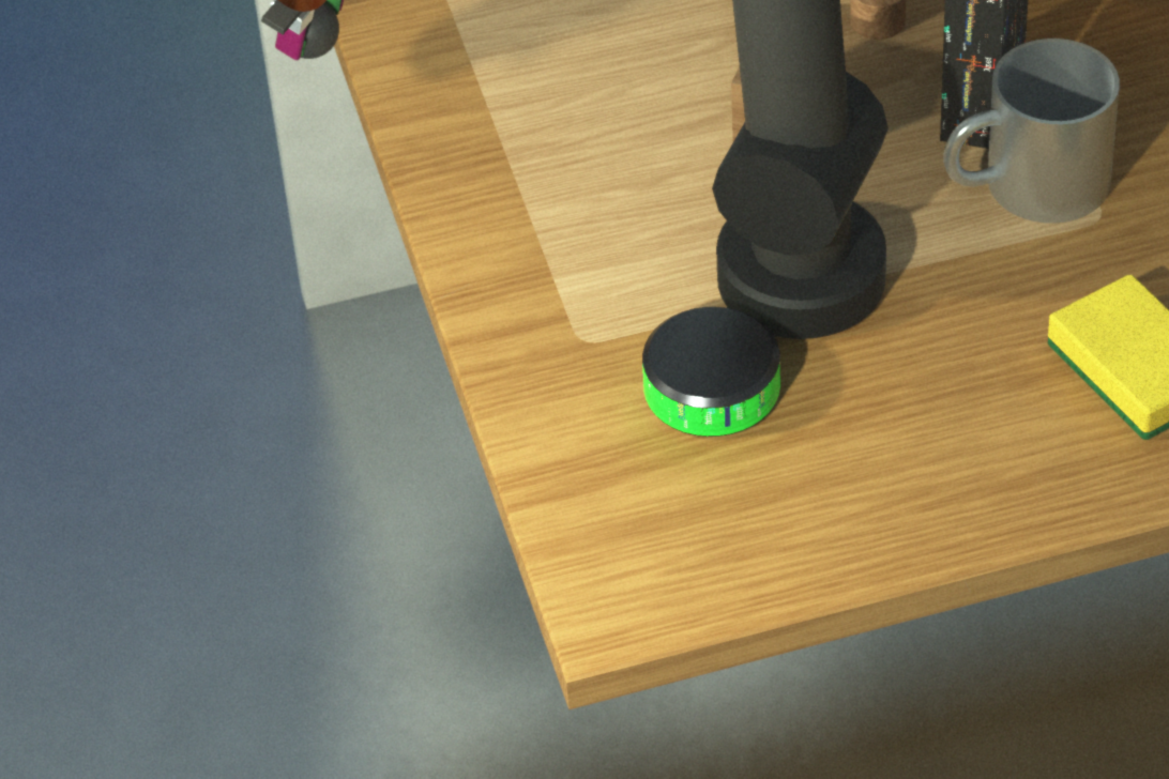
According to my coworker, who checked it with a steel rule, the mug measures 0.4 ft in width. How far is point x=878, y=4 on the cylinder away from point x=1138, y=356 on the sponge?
1.6 ft.

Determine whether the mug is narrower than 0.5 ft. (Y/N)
Y.

